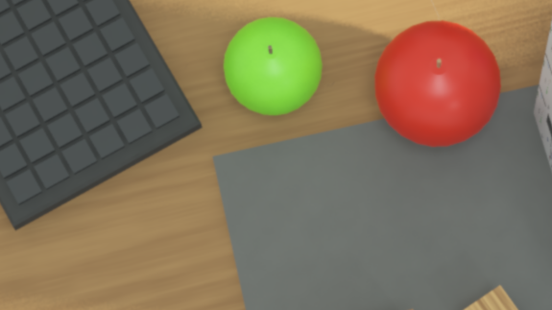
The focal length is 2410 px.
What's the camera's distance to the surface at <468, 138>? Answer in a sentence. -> The surface at <468, 138> sits 1.48 meters from the camera.
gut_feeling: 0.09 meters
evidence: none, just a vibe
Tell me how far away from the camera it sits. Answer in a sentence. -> In camera coordinates, the surface at <468, 138> has a depth of 1.48 meters.
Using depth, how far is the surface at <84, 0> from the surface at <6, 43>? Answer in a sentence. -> The 3D distance between the surface at <84, 0> and the surface at <6, 43> comes to 0.05 meters.
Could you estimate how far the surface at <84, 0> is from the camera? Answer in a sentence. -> The distance from the camera to the surface at <84, 0> is 1.5 meters.
